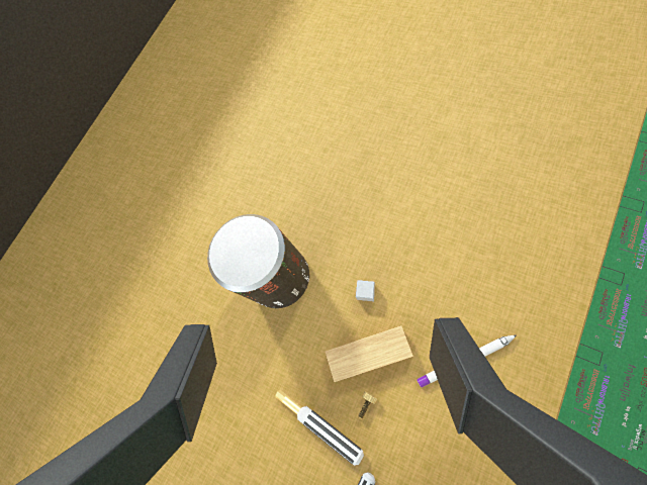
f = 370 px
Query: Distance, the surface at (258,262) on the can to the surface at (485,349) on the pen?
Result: roughly 9.3 inches
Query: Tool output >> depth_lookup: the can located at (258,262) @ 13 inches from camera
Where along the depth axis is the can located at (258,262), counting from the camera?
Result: 13 inches
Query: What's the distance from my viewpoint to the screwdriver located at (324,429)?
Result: roughly 14.4 inches
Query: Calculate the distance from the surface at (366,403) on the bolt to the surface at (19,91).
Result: roughly 22.6 inches
